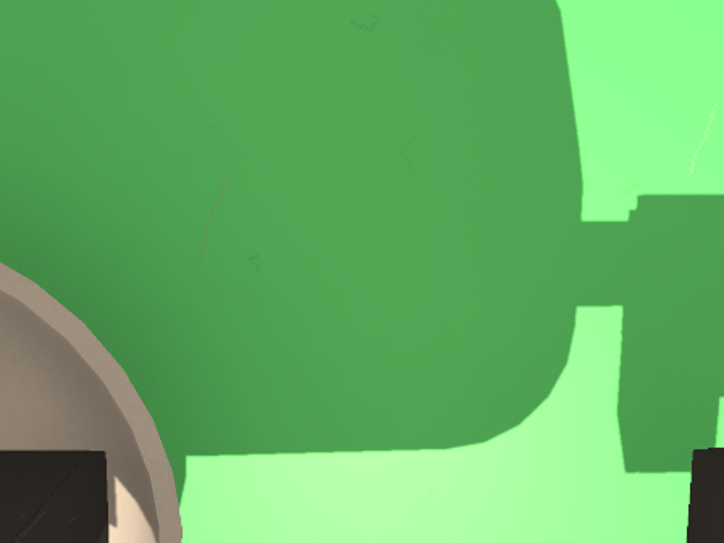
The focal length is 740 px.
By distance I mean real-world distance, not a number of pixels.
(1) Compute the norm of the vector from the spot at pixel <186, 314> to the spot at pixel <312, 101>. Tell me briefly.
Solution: Somewhere around 1.5 inches.
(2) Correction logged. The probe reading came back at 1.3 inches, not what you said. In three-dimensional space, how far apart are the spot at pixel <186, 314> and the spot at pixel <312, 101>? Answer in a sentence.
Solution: That's given as 1.3 inches.
